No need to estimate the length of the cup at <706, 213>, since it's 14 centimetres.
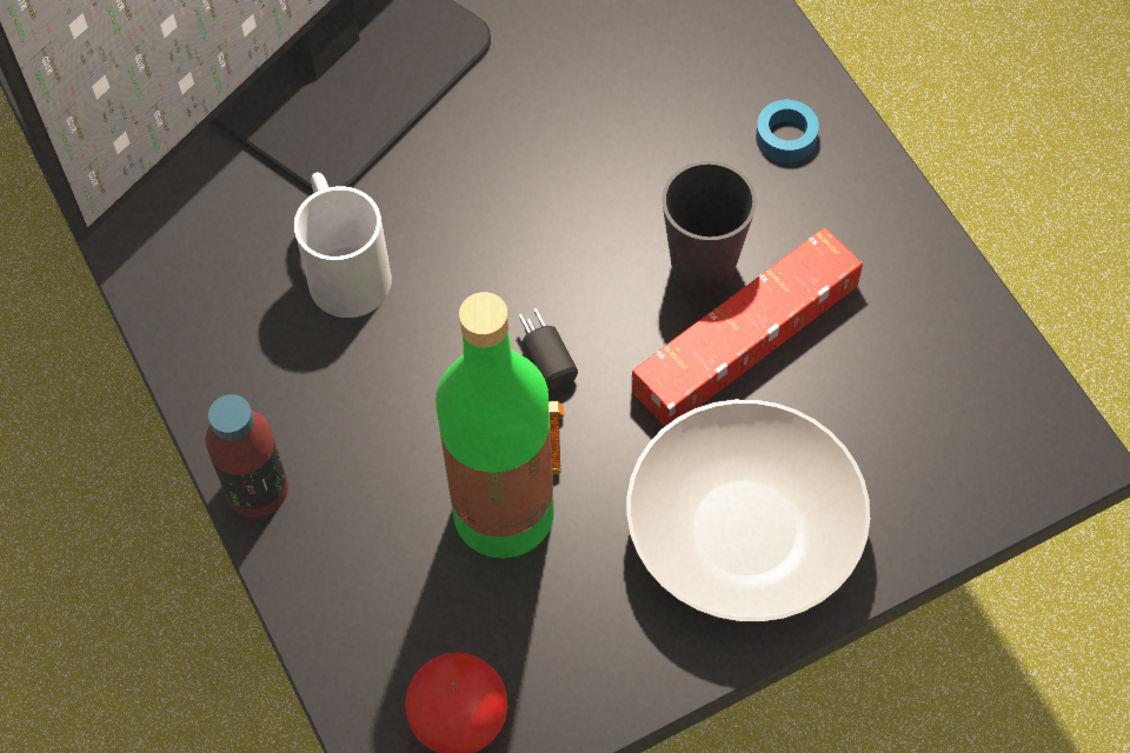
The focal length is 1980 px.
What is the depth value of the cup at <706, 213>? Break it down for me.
Real span ≈ 14.0 cm (from the question)
Endpoints: (681, 285), (721, 163)
Span in the image = √((721 − 681)² + (285 − 163)²) = 128 px
Depth = focal length × real span ÷ span in the image = 1980 × 14.0 ÷ 128 = 216.6 cm
